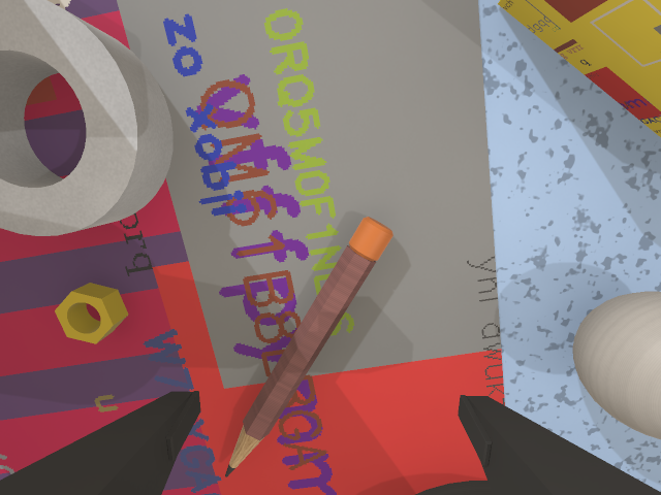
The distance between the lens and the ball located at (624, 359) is 88 mm.
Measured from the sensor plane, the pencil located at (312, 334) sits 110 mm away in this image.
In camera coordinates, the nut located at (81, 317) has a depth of 117 mm.
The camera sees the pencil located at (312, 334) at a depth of 110 mm.
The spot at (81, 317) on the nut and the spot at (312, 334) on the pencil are 80 mm apart.
